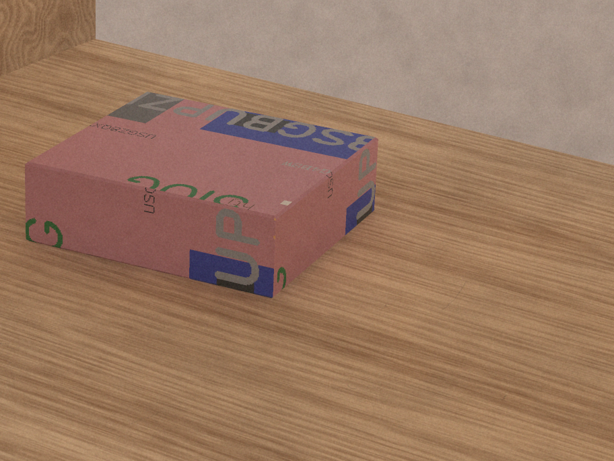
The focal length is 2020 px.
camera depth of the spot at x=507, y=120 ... 3473 millimeters
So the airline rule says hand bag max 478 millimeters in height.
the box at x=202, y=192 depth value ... 614 millimeters
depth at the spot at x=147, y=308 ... 600 millimeters
